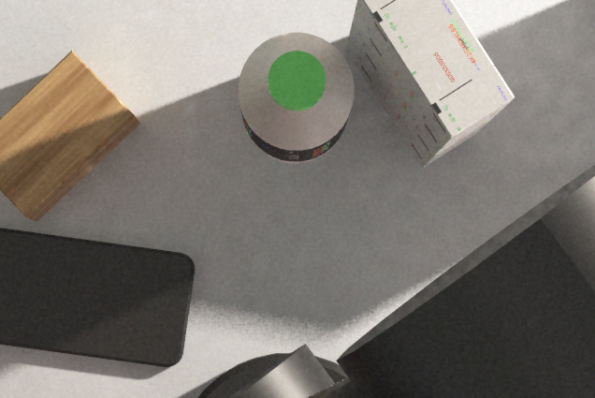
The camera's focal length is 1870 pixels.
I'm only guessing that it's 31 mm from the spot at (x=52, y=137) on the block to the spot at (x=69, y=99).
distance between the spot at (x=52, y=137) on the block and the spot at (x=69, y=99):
24 mm
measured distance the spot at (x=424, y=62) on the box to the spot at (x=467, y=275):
457 mm
